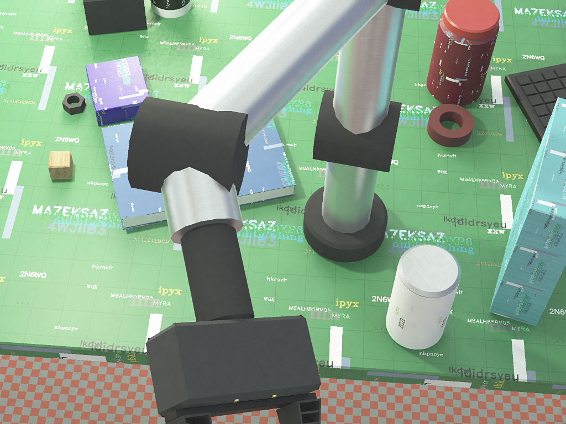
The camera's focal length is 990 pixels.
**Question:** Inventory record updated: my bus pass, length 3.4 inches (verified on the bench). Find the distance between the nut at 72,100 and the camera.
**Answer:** Roughly 51.5 inches.

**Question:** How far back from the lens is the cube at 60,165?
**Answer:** Roughly 47.9 inches.

